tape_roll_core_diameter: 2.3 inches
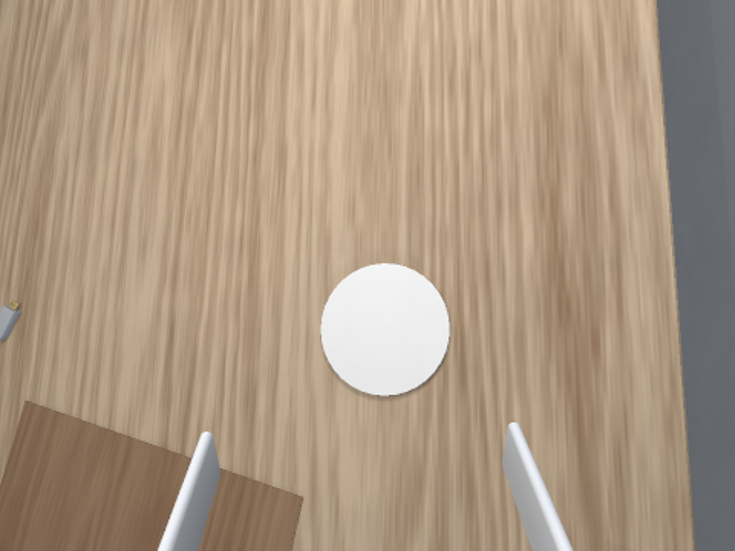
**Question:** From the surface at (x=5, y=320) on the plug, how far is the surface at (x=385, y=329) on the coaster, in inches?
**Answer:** 13.3

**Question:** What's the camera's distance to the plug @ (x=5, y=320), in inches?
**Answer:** 16.4

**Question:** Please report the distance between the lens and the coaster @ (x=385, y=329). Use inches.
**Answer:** 13.3

